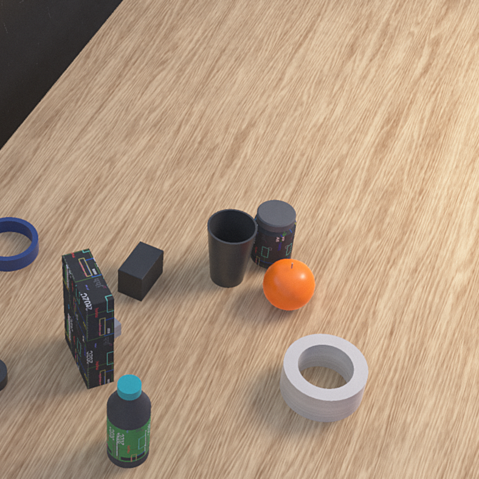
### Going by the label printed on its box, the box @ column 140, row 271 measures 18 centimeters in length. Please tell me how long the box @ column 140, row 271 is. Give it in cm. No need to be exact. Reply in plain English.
You said it's 18 centimeters.

